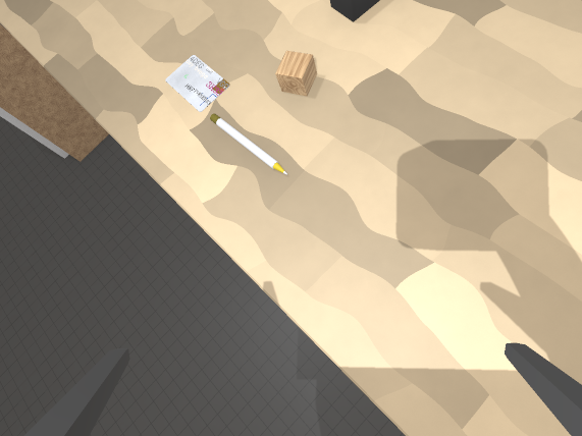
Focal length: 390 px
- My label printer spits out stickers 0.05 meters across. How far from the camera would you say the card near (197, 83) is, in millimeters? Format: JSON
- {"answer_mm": 518}
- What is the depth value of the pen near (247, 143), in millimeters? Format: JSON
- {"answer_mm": 454}
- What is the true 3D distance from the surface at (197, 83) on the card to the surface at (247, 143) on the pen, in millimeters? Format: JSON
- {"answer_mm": 134}
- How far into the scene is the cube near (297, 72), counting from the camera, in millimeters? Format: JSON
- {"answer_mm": 444}
